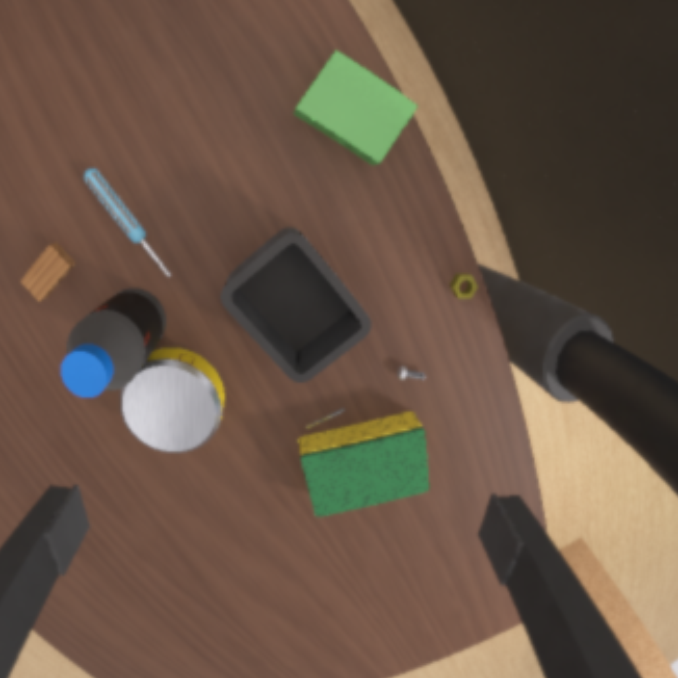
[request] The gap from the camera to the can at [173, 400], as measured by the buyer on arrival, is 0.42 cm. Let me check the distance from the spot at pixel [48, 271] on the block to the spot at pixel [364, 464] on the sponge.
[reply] 30.8 cm.
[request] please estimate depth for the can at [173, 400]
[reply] Roughly 33.3 cm. The 0.42 cm figure must have the wrong number or unit.
